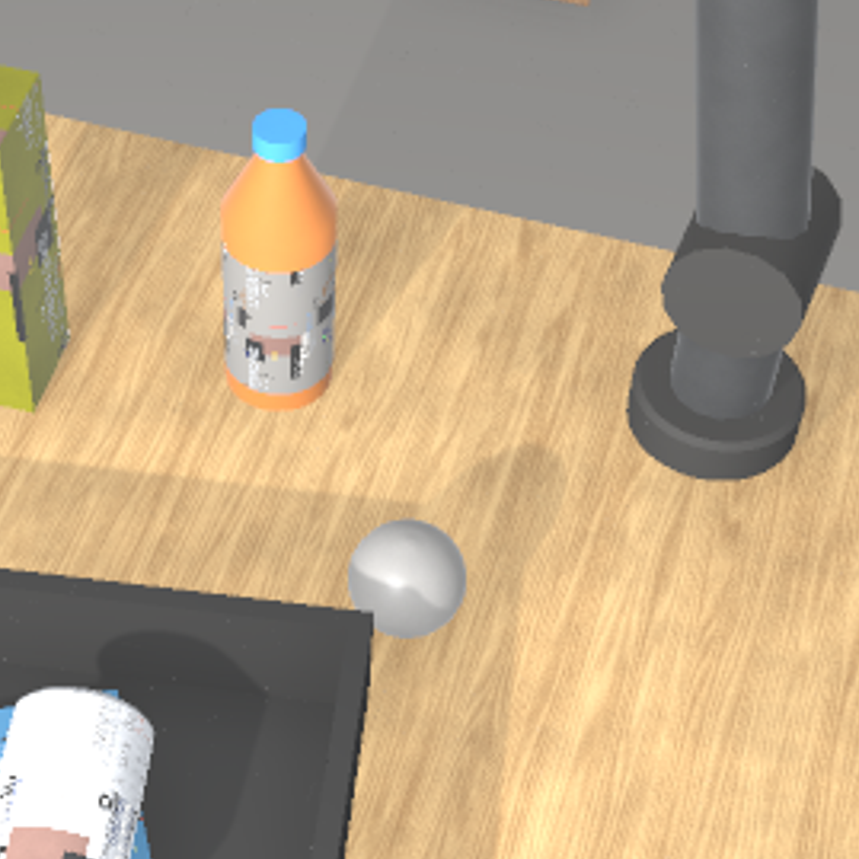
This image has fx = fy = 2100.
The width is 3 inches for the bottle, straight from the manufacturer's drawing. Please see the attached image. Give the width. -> 3 inches
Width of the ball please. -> 3 inches
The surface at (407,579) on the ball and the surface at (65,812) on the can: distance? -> 11.5 inches
